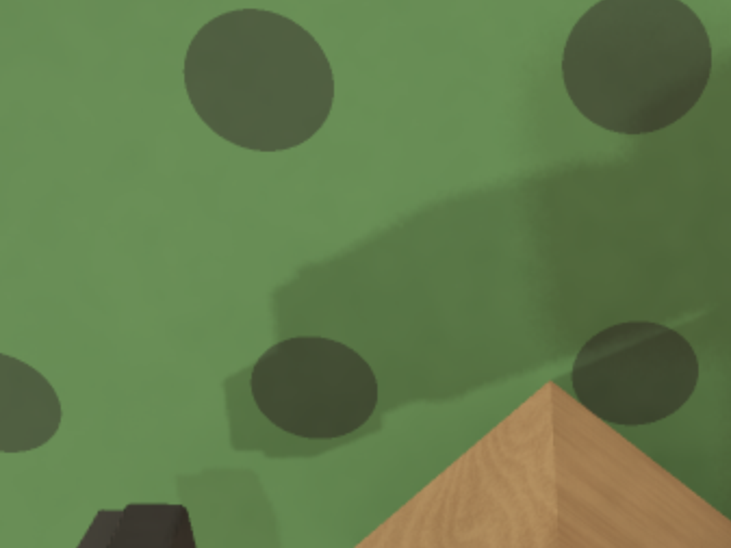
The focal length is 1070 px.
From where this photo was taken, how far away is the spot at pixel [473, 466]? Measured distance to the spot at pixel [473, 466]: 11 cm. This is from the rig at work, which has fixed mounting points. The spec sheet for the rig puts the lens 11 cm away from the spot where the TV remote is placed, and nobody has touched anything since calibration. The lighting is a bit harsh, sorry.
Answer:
The depth is 11 cm.
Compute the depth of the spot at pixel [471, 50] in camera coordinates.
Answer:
9 cm.
